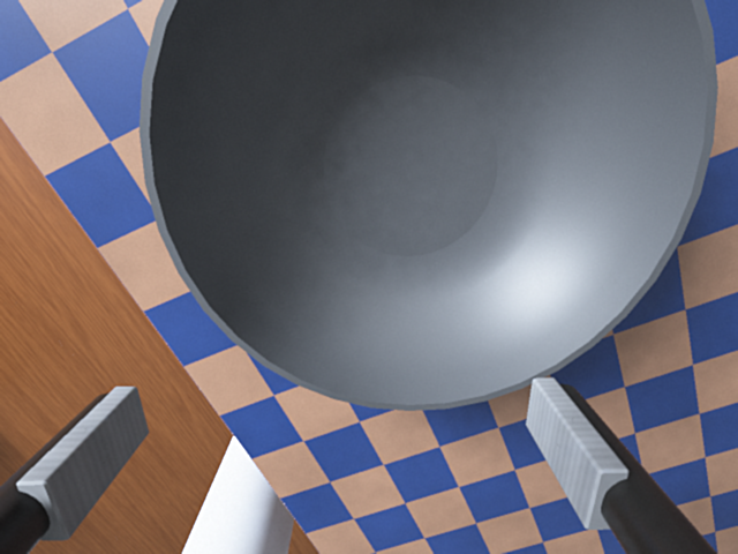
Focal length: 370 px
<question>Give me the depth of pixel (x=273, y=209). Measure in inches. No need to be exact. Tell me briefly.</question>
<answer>Along the camera's viewing axis, pixel (x=273, y=209) is 6 inches out.</answer>
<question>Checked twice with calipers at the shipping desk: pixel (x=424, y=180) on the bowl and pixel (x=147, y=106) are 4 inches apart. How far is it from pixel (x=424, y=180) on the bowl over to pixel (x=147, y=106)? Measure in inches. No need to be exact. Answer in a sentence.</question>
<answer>In the real scene, pixel (x=424, y=180) on the bowl and pixel (x=147, y=106) are separated by 4 inches, point to point.</answer>
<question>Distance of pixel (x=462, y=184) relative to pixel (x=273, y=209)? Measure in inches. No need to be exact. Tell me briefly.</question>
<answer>Between pixel (x=273, y=209) and pixel (x=462, y=184), the distance is 3 inches.</answer>
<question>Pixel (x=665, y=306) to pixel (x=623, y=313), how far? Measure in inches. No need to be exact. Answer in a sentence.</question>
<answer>In the real scene, pixel (x=665, y=306) and pixel (x=623, y=313) are separated by 3 inches, point to point.</answer>
